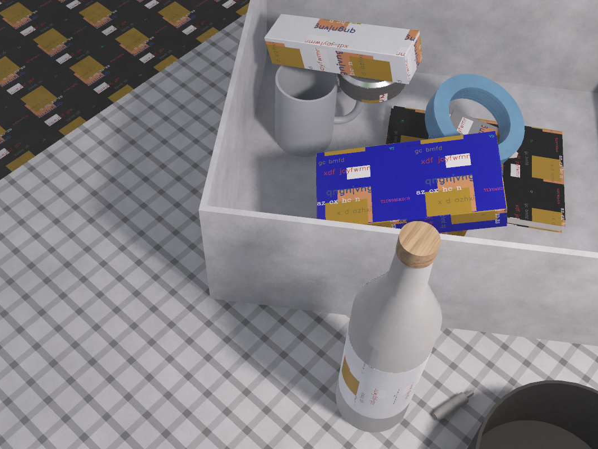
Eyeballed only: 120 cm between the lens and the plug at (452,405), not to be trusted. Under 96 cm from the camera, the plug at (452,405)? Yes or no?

Yes

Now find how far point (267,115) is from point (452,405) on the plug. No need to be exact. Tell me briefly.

My estimate is 45 cm.

